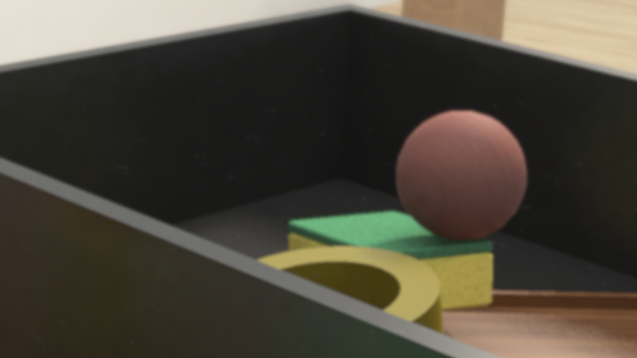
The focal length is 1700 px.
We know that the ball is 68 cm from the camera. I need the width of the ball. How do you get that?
Distance = 68.0 cm (as stated)
Edges: (397, 176), (526, 176)
Span in the image = 526 - 397 = 129 px
True span = distance × span in the image / focal length = 68.0 × 129 / 1700 = 5.2 cm
